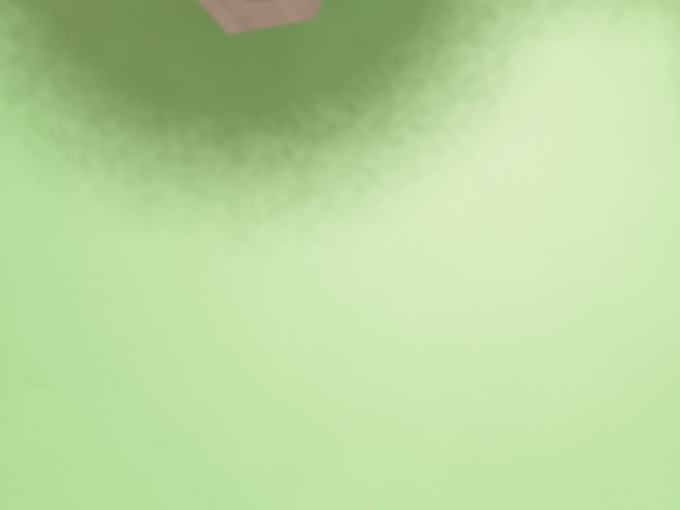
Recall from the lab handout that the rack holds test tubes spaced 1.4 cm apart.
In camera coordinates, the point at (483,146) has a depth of 17 cm.
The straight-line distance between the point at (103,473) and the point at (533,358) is 5.5 cm.
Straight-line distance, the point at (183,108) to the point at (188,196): 1 cm.
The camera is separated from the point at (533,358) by 17.9 cm.
